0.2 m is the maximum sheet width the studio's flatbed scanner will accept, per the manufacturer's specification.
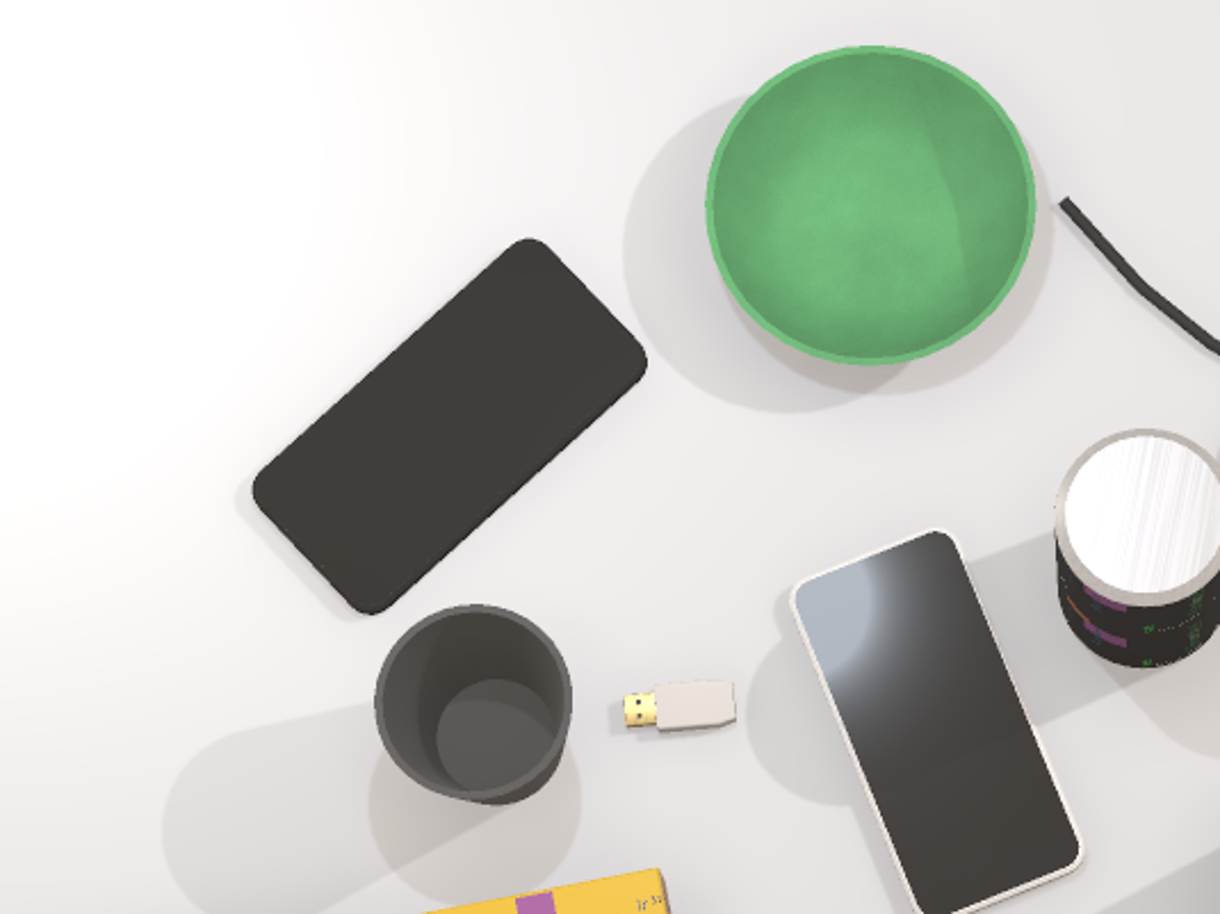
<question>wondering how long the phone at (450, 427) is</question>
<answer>0.15 m</answer>
